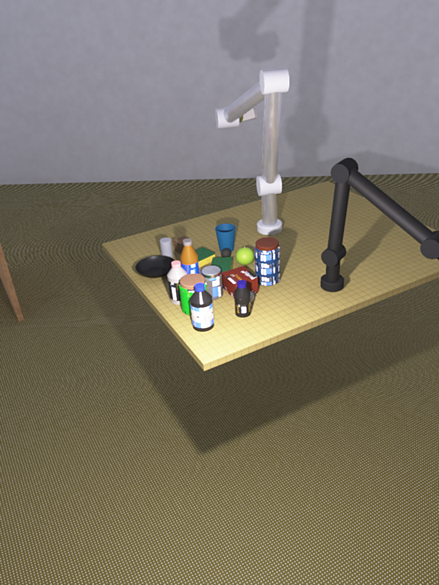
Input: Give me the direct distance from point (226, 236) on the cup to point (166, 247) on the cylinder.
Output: ~0.8 ft
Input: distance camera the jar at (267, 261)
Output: Its depth is about 6.1 ft.
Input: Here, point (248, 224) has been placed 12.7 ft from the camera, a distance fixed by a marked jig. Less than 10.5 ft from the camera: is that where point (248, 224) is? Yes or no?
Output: No
